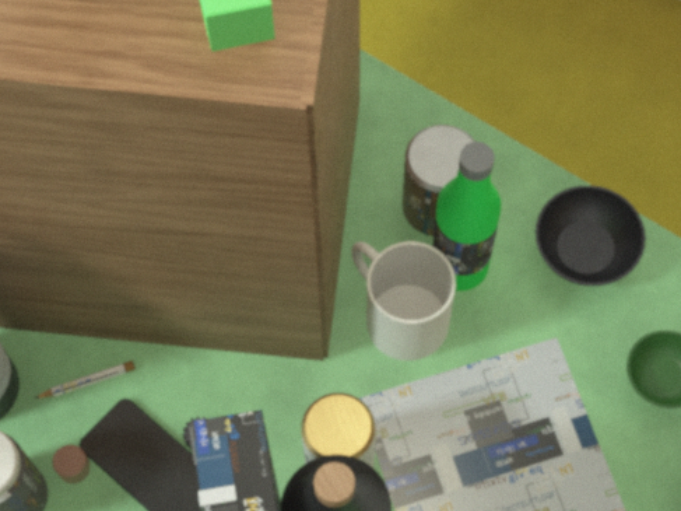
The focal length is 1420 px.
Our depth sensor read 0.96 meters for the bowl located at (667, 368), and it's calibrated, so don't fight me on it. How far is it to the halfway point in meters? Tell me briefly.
Going by the figure you gave, it's 0.48 meters.
